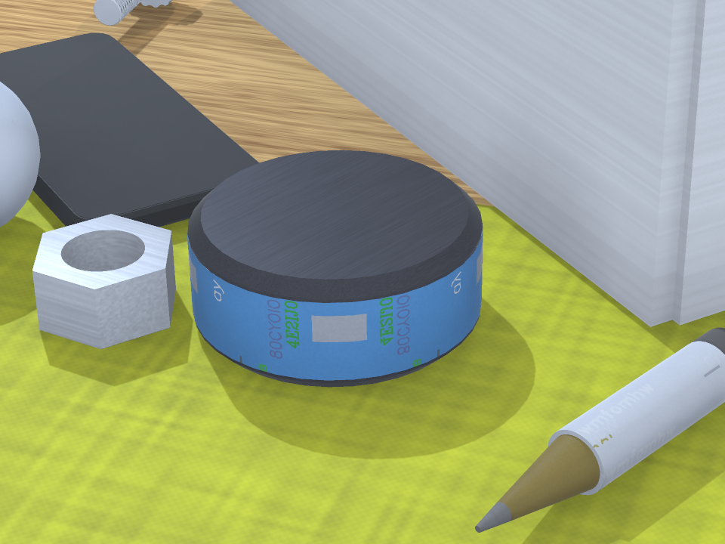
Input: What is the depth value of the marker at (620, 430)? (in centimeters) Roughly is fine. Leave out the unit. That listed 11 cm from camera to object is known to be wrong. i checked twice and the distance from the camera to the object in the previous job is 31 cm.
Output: 48
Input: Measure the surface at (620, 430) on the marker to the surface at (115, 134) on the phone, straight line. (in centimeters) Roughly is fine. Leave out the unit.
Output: 24
